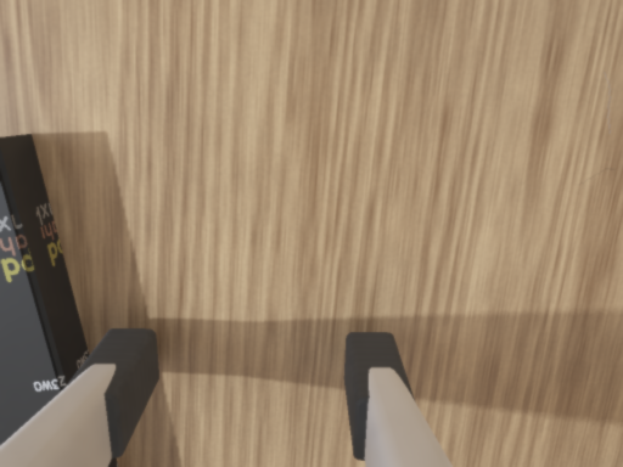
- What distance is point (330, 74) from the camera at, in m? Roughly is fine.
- Relative to the camera, point (330, 74) sits at a depth of 0.09 meters.
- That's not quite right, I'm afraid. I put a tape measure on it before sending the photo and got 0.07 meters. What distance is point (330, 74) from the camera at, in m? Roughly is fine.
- The z-distance from the camera to point (330, 74) is 0.07 meters.
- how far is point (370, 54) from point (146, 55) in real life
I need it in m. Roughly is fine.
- The direct distance between point (146, 55) and point (370, 54) works out to 0.03 meters.
